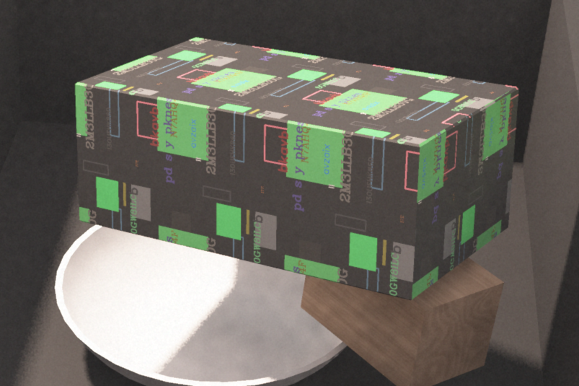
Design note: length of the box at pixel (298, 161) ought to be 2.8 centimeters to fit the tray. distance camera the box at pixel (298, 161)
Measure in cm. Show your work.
True span ≈ 18.4 cm
Endpoints: (77, 133), (509, 200)
Span in pixels = √((509 − 77)² + (200 − 133)²) = 437 px
Focal length ≈ 1580 px
Depth = focal length × true span / span in pixels = 1580 × 18.4 / 437 = 66.5 cm
